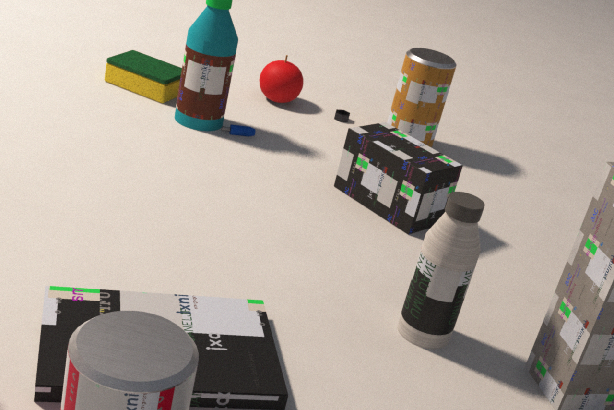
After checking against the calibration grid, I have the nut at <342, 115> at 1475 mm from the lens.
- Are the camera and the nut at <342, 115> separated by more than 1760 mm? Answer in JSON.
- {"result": false}
